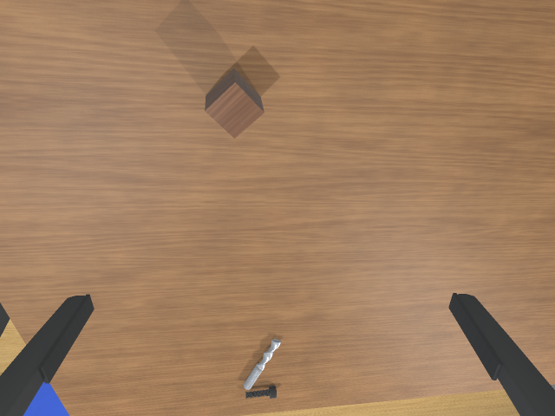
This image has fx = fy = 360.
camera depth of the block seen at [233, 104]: 265 mm.
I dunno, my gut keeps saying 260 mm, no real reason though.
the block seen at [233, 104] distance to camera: 265 mm.
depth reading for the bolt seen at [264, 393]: 591 mm.
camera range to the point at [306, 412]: 2268 mm.
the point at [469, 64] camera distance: 301 mm.
